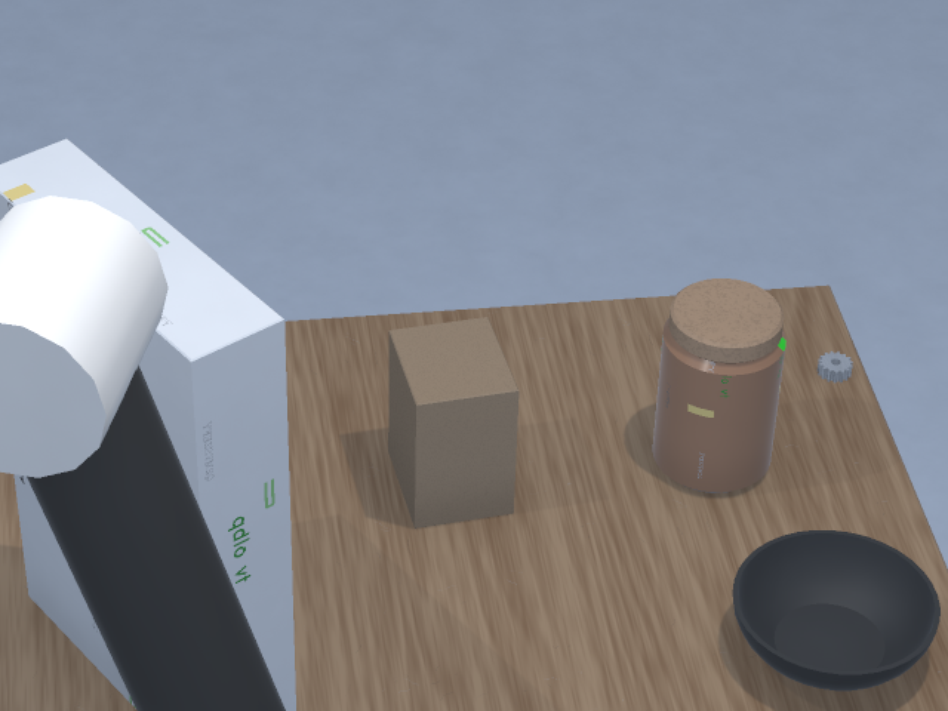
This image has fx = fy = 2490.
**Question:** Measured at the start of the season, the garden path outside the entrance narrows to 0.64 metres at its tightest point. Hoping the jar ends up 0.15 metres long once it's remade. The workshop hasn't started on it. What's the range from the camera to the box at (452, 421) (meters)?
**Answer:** Somewhere near 1.46 metres.

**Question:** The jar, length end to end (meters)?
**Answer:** Estimated 0.13 metres.

